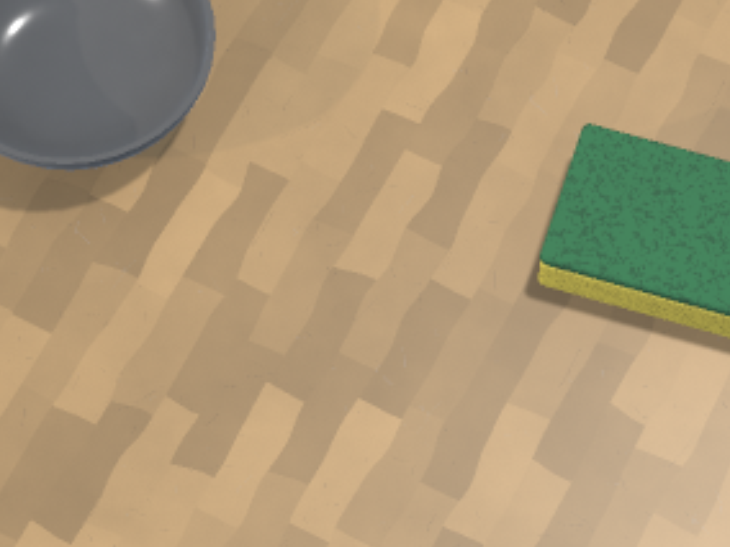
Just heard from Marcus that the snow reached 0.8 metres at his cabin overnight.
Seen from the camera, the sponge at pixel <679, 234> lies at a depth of 1.3 metres.
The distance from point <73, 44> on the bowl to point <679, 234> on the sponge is 0.3 metres.
